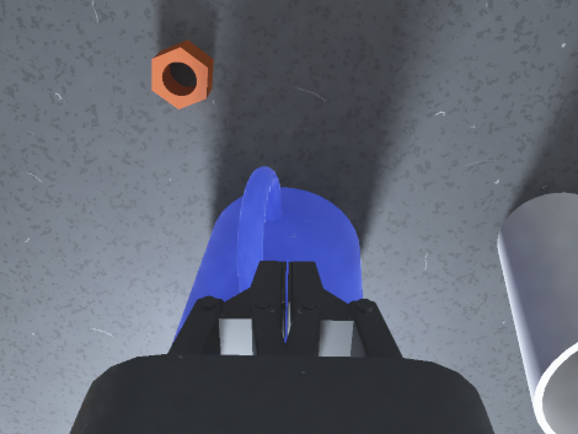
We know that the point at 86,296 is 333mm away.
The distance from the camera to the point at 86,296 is 333mm.
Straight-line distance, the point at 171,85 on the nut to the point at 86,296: 158mm.
